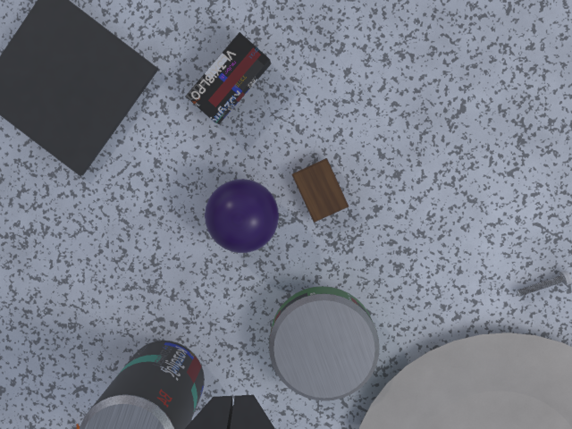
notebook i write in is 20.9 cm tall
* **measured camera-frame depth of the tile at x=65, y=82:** 47.3 cm.
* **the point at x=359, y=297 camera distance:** 49.5 cm.
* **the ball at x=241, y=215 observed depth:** 43.3 cm.
